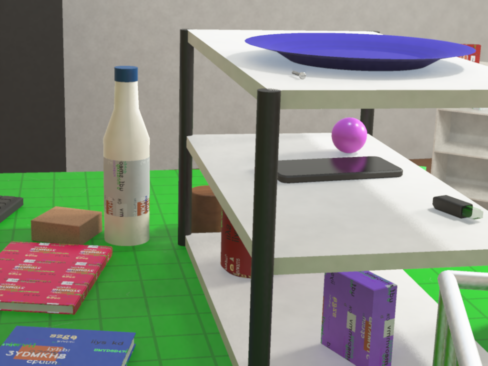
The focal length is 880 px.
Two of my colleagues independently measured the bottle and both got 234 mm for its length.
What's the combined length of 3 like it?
702 mm
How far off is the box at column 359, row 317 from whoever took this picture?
about 801 mm
